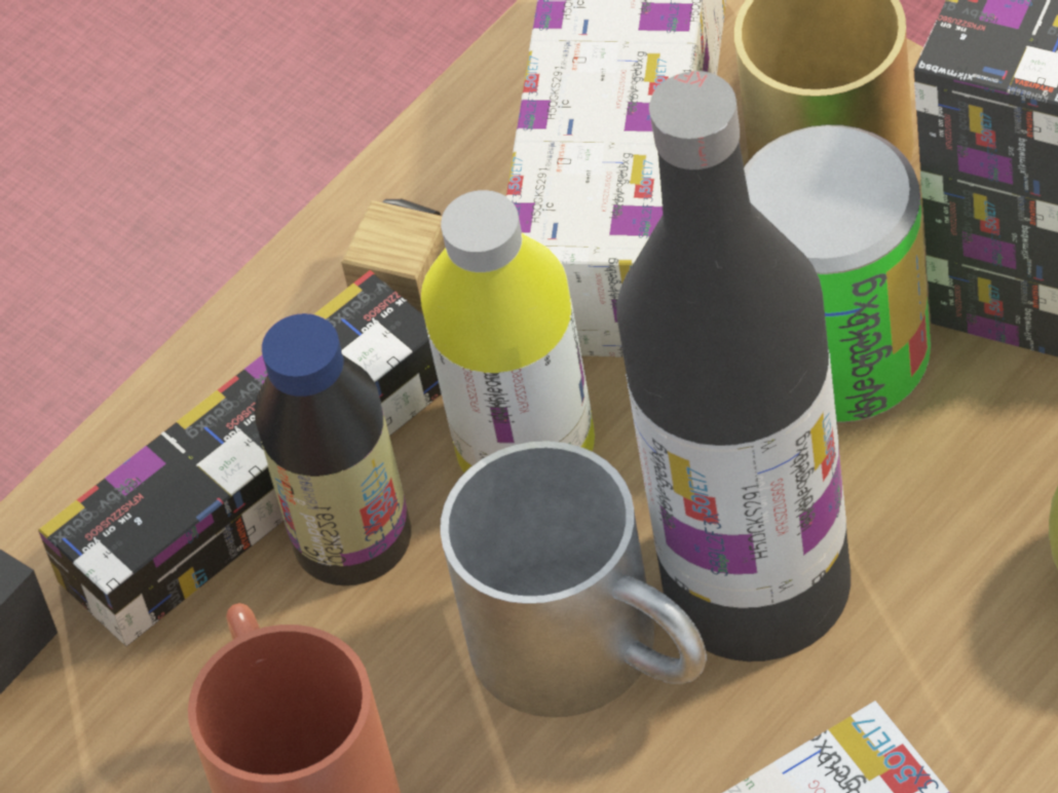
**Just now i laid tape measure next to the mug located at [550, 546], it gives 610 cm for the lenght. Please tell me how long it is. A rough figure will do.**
I think there's been a mix-up: it looks like 11 cm, not 610 cm.

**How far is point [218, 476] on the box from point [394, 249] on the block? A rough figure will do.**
13 cm.

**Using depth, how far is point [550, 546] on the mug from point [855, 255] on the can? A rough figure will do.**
17 cm.

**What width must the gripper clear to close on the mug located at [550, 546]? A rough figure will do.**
7 cm.

